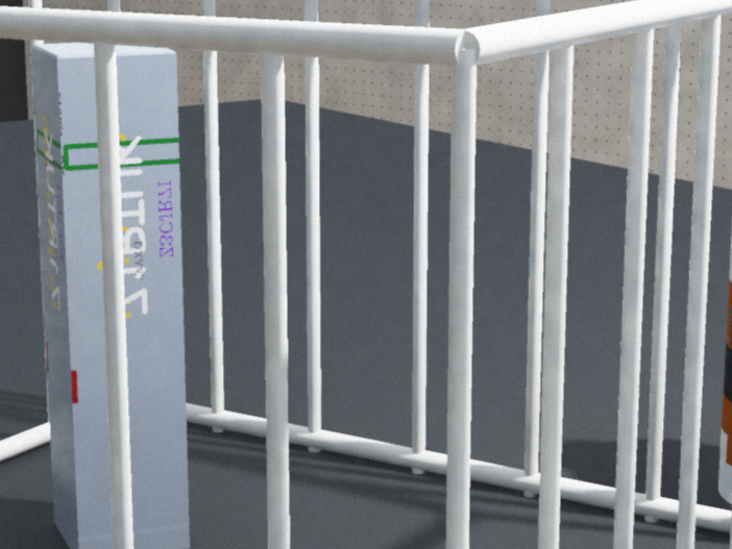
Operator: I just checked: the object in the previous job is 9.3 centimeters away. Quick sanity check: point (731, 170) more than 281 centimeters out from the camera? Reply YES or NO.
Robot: YES
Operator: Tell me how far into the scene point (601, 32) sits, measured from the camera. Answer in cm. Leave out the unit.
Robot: 42.9
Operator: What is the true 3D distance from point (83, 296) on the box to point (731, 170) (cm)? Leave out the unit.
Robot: 297.1
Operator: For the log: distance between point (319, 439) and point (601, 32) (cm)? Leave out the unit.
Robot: 33.2
